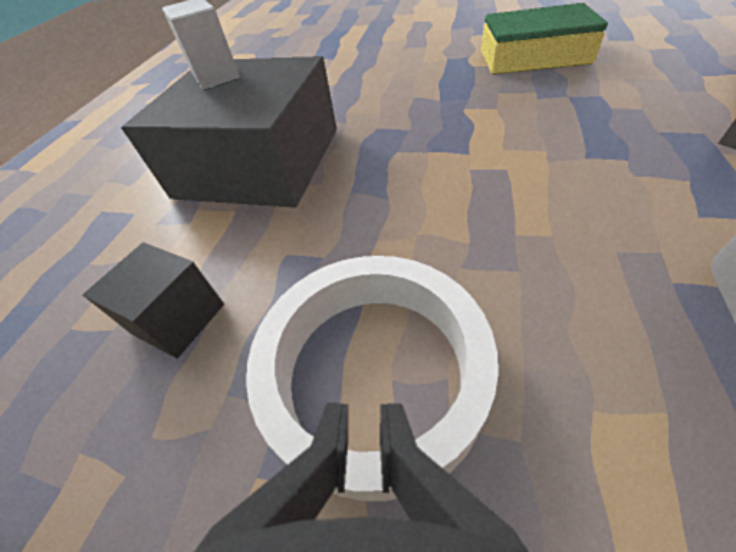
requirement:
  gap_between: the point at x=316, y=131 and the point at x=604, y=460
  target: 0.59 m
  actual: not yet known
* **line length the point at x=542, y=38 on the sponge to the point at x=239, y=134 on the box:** 0.277 m.
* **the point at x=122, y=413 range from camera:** 0.161 m.
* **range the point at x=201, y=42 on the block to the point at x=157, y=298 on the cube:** 0.168 m.
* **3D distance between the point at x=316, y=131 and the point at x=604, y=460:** 0.247 m.
